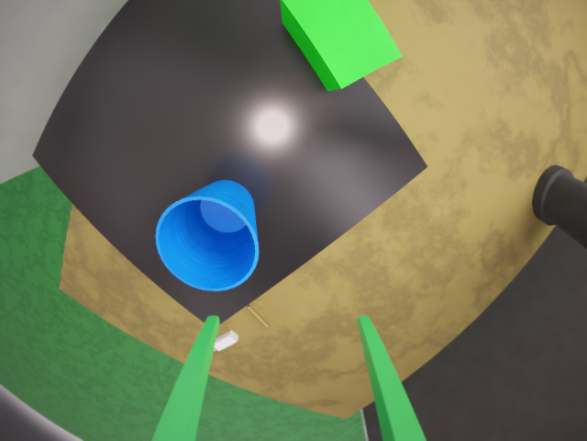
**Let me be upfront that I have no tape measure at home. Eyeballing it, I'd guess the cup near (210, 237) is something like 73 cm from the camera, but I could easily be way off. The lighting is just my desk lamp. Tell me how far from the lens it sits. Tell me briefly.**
I'd say 31.1 cm.

